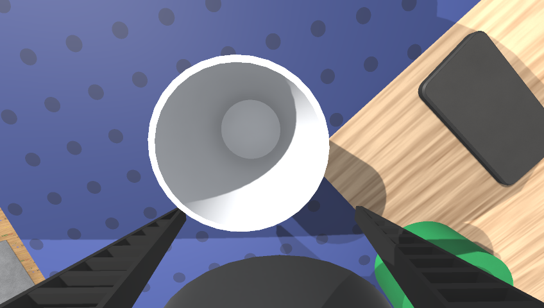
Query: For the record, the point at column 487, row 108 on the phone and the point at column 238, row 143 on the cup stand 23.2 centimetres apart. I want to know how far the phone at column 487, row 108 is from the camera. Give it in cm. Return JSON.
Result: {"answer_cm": 19.2}
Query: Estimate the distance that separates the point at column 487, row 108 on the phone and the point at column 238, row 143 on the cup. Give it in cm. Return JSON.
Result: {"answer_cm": 23.2}
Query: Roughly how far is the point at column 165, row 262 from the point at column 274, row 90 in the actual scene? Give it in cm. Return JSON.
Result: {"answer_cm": 21.6}
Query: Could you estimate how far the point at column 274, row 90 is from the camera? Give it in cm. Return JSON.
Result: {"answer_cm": 12.6}
